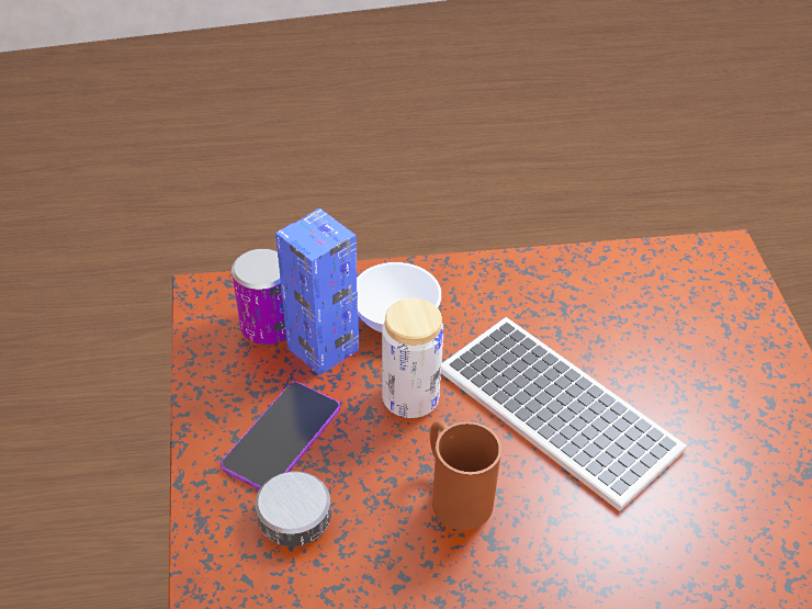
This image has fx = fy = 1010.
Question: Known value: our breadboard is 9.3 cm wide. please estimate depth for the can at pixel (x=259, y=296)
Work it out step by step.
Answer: Real size ≈ 6.0 cm
Edges: (235, 299), (281, 294)
Size in pixels = √((281 − 235)² + (299 − 294)²) = 46 px
Depth = focal length × real size / size in pixels = 1010 × 6.0 / 46 = 131.7 cm
